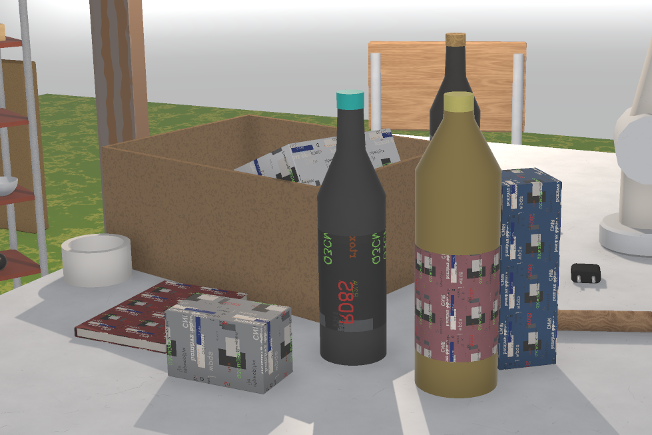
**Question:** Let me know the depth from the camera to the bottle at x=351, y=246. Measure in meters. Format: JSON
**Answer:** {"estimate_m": 1.28}

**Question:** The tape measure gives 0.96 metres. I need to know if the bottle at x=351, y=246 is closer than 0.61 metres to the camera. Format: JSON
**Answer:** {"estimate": false}

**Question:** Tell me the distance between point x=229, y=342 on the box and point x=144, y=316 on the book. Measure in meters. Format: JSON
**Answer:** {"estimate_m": 0.17}

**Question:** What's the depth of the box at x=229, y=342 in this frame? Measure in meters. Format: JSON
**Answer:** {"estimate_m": 0.94}

